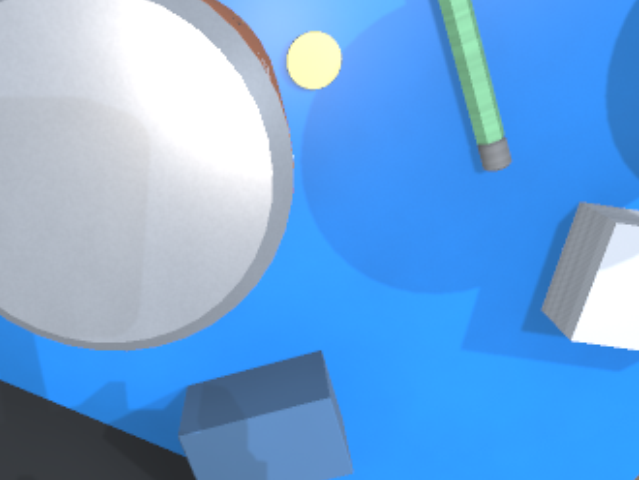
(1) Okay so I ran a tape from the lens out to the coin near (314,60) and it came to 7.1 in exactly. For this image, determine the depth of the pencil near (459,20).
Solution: approx. 6.9 in
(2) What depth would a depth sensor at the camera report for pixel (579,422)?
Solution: approx. 8.9 in
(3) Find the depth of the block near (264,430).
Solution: approx. 7.2 in
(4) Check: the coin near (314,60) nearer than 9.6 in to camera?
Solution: yep
